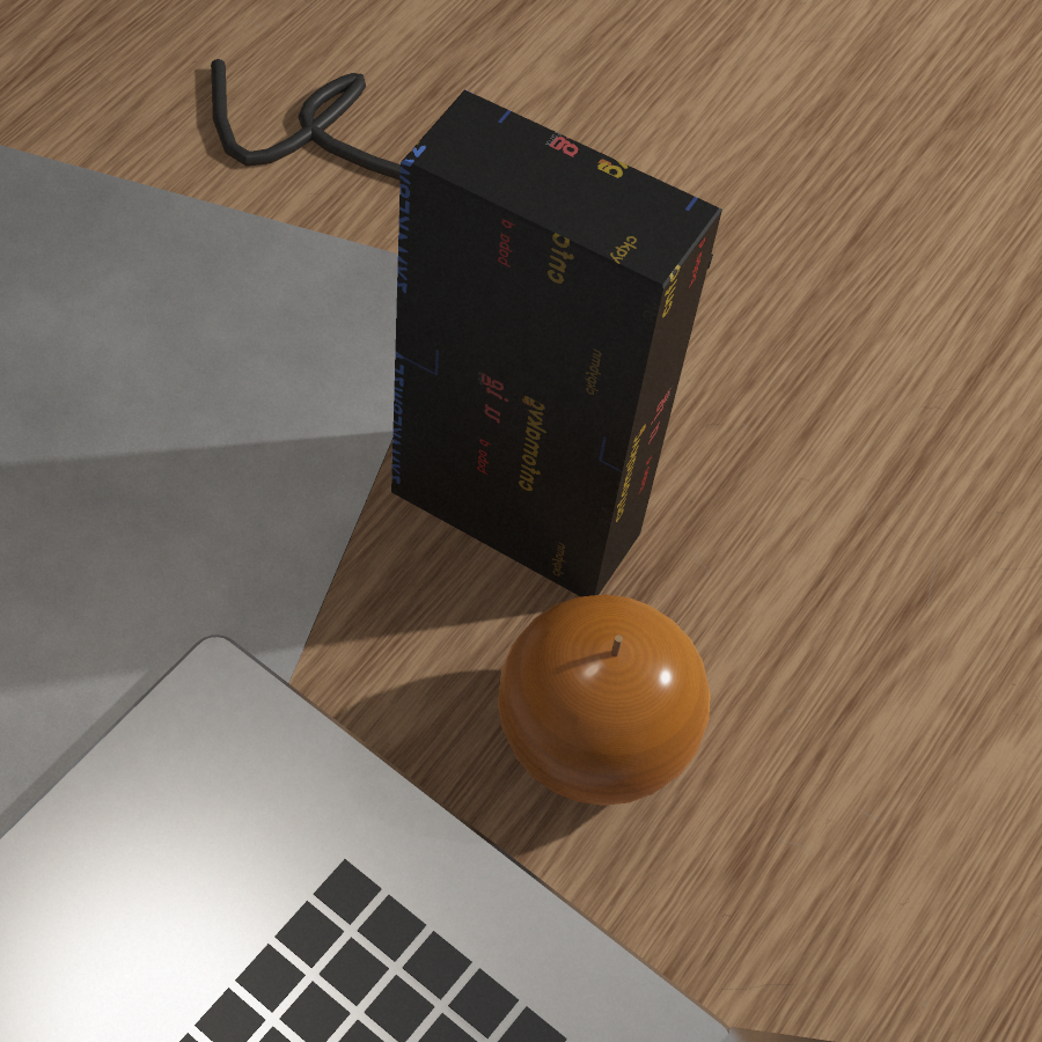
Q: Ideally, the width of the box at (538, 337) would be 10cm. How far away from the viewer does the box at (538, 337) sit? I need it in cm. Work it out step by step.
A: Physical size ≈ 9.5 cm
Edge pixels: (397, 311), (677, 382)
Size in pixels = √((677 - 397)² + (382 - 311)²) = 289 px
Focal length ≈ 1780 px
Distance = focal length · physical size / size in pixels = 1780 · 9.5 / 289 = 58.5 cm
